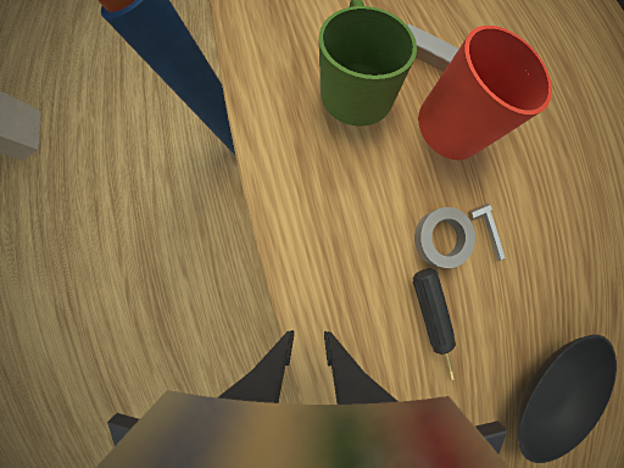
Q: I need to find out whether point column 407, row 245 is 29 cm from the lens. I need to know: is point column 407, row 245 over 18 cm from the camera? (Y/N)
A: Y
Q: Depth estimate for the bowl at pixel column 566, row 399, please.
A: 23.8 cm
